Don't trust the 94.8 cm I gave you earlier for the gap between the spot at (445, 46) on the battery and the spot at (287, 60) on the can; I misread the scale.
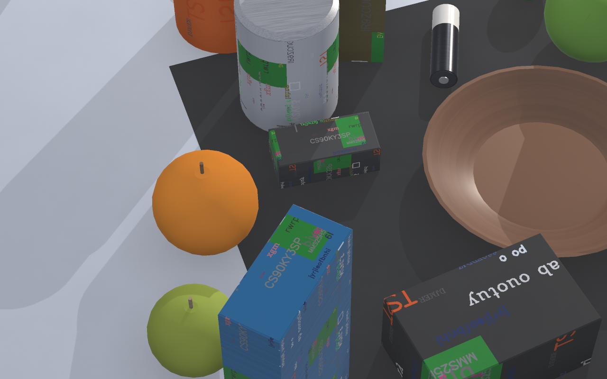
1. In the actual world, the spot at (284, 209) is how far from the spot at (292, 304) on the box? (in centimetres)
25.4 cm
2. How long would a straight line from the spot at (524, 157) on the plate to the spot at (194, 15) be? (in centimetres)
27 cm
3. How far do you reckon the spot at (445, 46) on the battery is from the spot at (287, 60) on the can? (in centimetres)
15.3 cm
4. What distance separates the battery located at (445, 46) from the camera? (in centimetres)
113.4 cm
